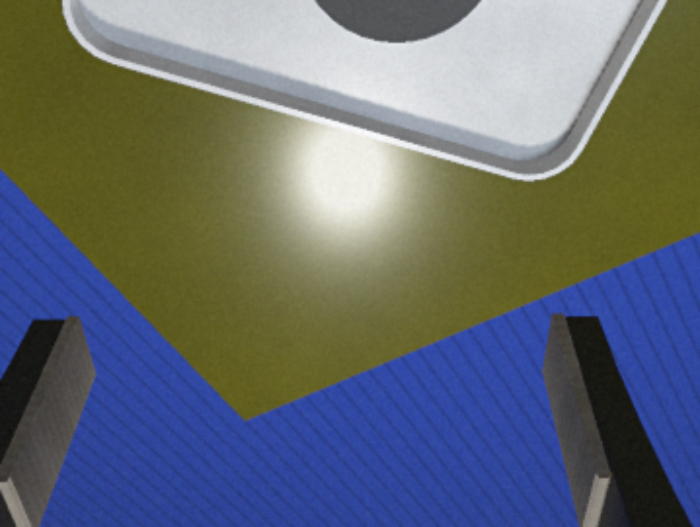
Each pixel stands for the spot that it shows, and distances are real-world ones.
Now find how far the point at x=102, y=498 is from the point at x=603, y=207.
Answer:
Approx. 160.2 cm.
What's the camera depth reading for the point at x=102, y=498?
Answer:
Approx. 177.8 cm.
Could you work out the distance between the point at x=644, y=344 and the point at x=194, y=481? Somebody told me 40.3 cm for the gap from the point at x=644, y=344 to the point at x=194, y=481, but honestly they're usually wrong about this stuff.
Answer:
Approx. 96.9 cm.
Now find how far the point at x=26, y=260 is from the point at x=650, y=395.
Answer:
Approx. 120.1 cm.
